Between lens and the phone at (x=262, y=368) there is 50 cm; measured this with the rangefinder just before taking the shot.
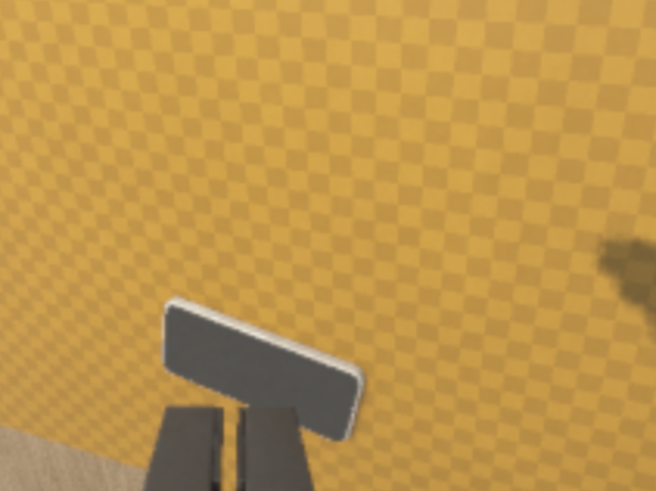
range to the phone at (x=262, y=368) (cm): 50
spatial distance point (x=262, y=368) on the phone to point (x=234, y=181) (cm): 13.6
